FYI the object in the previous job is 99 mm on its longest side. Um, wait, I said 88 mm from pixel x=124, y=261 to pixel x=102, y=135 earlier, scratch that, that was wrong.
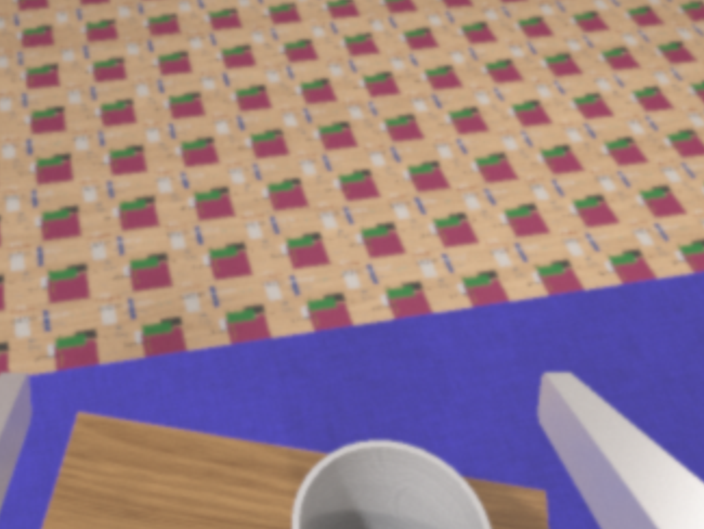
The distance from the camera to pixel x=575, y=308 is 662 mm.
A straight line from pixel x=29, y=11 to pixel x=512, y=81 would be 1225 mm long.
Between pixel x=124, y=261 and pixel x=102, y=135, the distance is 370 mm.
